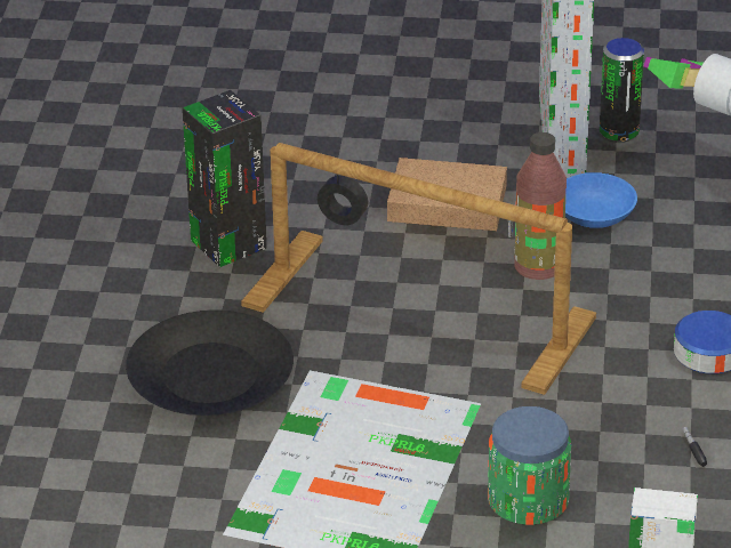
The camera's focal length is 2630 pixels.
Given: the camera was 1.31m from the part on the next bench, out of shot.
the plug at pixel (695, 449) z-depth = 2.97m.
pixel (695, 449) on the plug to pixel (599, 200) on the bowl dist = 0.5m.
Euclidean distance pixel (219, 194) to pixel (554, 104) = 0.46m.
